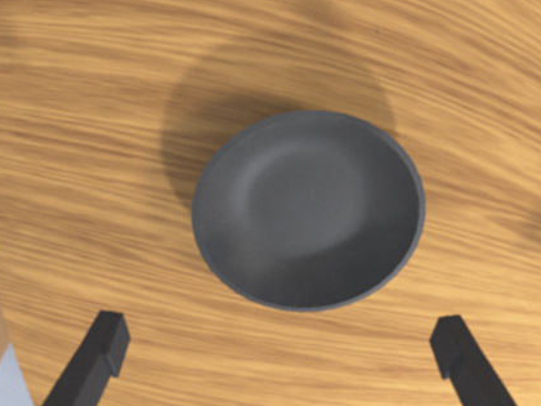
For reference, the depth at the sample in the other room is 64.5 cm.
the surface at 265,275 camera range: 19.4 cm
